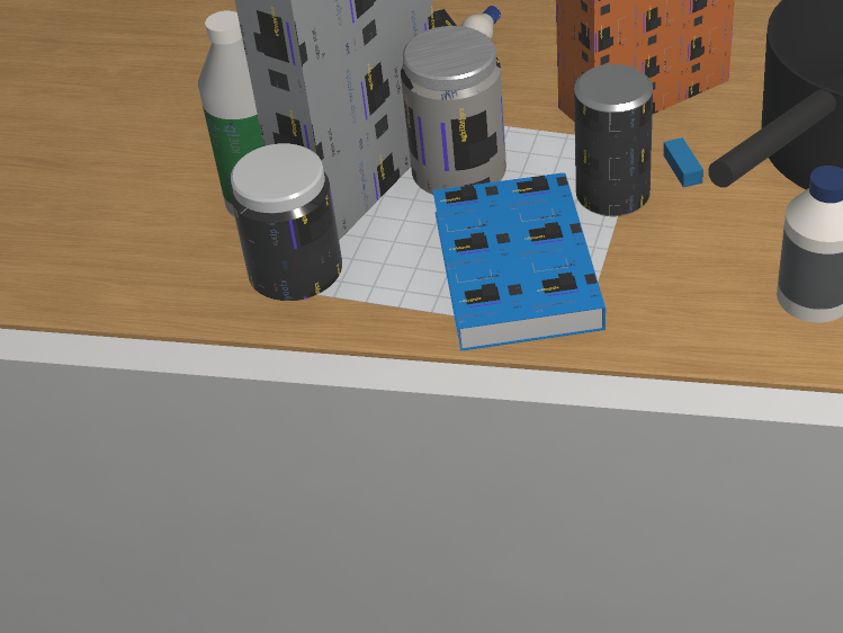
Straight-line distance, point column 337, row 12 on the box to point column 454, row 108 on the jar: 13.6 cm.
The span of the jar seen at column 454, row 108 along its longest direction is 13.9 cm.
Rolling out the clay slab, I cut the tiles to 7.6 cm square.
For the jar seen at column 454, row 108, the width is 8.3 cm.
